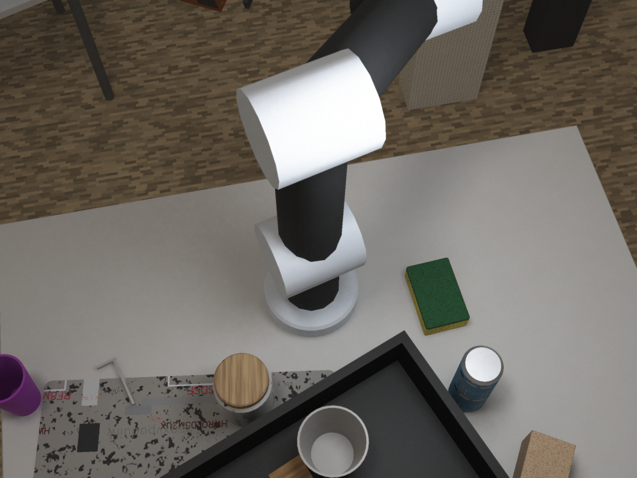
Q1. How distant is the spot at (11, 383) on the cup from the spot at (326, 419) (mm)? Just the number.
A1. 443

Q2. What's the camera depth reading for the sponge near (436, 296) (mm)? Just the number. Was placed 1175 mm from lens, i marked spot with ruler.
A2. 1175

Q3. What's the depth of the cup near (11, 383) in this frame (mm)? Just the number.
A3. 1127

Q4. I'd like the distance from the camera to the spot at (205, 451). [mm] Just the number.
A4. 1030

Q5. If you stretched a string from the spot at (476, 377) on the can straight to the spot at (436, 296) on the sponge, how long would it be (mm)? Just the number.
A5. 188

